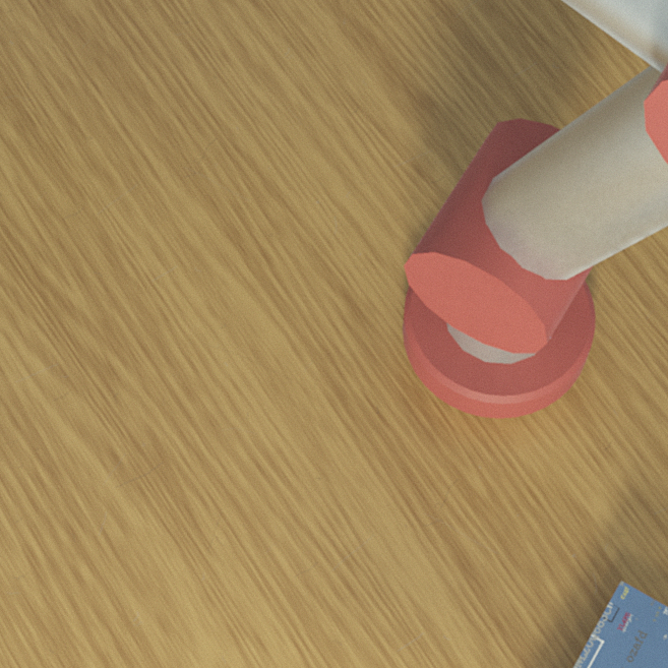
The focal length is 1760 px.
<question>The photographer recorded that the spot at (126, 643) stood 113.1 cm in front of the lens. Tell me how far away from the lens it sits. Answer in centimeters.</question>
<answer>113.1 centimeters</answer>
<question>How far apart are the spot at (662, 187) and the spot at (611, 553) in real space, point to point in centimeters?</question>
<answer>around 35.9 centimeters</answer>
